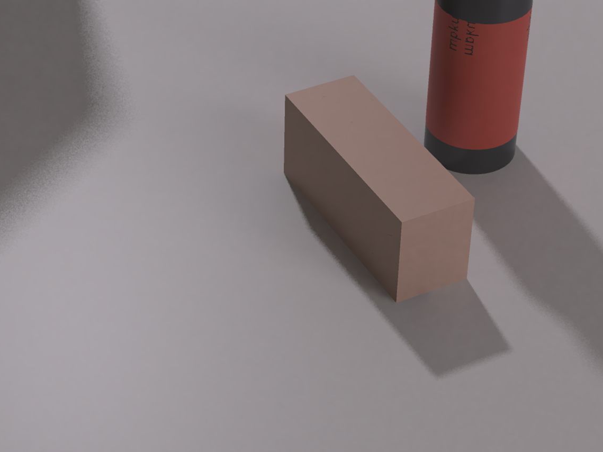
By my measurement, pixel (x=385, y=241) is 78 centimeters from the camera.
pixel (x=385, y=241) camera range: 78 centimeters
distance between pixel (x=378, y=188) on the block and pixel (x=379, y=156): 2 centimeters
